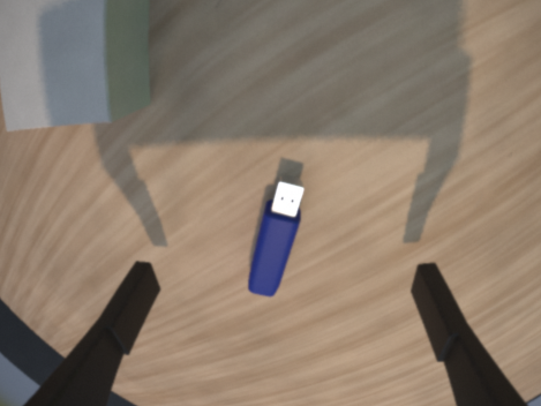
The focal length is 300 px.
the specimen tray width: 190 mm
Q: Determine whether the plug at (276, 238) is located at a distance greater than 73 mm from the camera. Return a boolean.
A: true
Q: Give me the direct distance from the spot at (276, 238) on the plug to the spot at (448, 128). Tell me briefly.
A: roughly 74 mm
